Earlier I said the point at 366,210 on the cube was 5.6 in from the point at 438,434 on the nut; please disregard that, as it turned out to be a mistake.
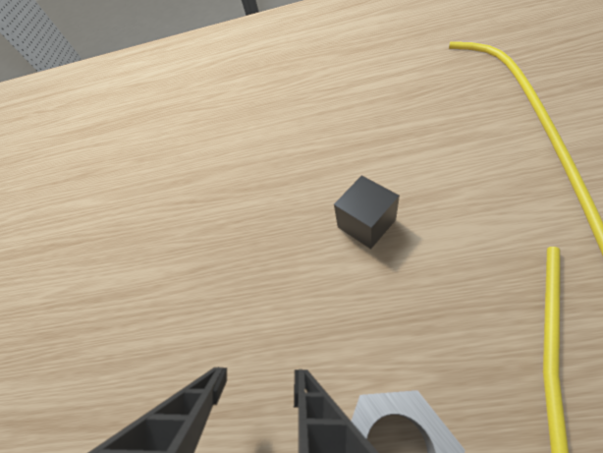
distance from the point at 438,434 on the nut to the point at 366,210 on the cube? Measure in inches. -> 3.9
